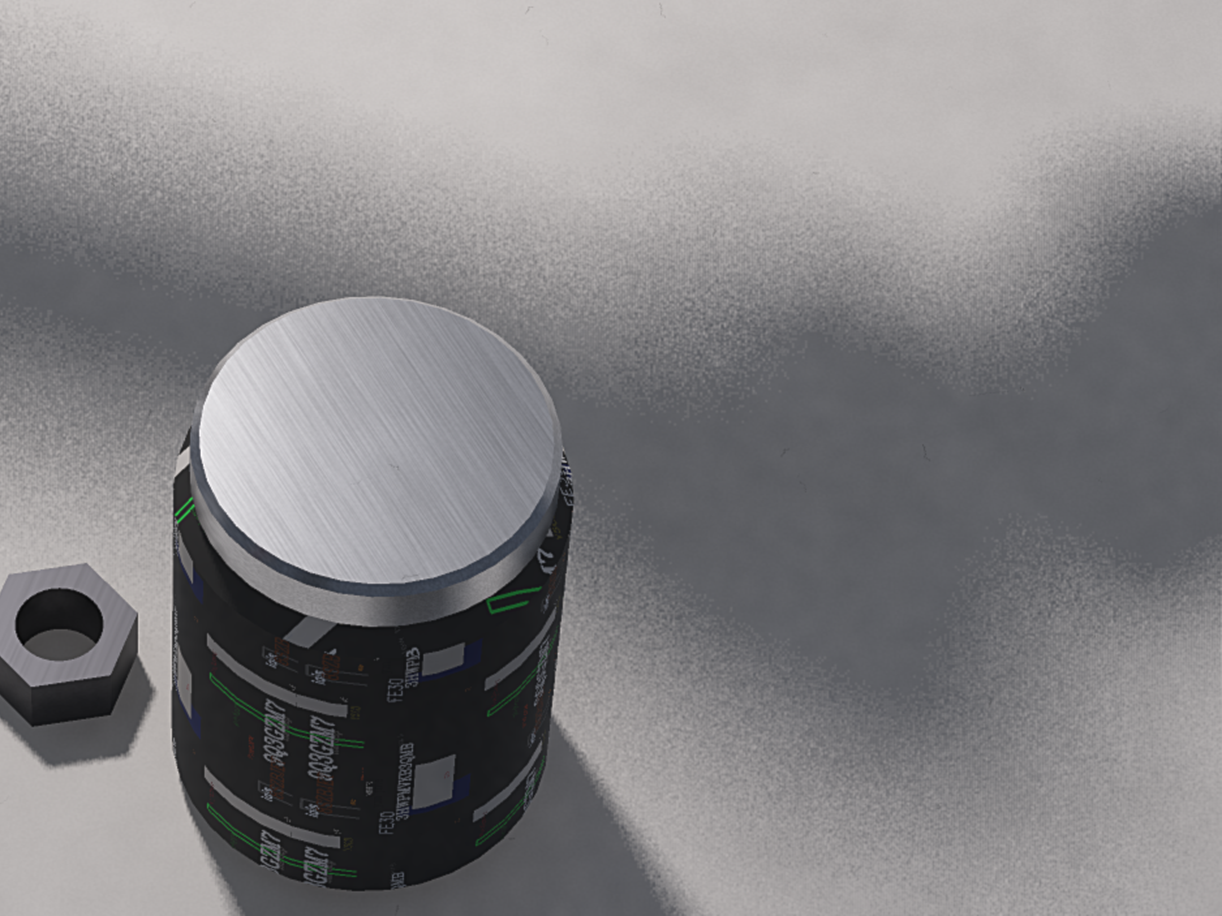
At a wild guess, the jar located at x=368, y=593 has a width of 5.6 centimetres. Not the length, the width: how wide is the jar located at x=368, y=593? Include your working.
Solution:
Distance ≈ 122.6 cm
Edges: (172, 572), (560, 614)
Size in pixels = √((560 − 172)² + (614 − 572)²) = 390 px
Focal length ≈ 5620 px
True size = distance × size in pixels ÷ focal length = 122.6 × 390 ÷ 5620 = 8.5 cm
